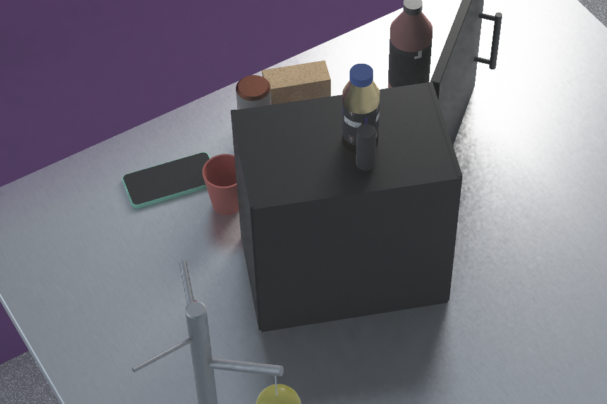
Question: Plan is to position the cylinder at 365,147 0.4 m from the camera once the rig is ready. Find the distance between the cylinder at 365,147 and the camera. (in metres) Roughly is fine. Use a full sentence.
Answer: Along the camera's viewing axis, the cylinder at 365,147 is 1.9 m out.

